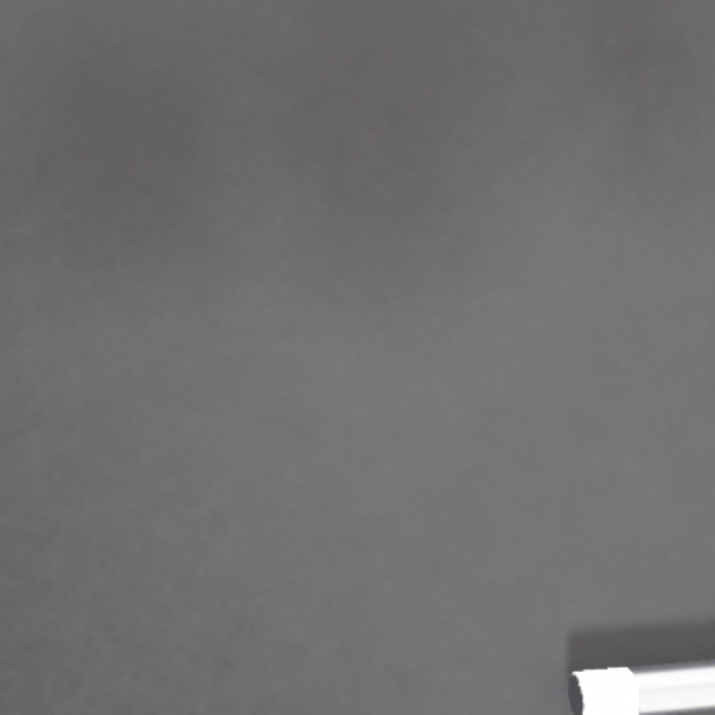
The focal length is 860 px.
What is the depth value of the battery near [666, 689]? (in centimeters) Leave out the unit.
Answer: 18.7
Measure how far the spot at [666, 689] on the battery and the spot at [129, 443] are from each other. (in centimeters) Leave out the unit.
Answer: 13
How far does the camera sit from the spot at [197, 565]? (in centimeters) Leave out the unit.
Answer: 19.1
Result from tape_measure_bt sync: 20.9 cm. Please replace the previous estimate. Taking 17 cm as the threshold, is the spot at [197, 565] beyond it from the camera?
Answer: yes
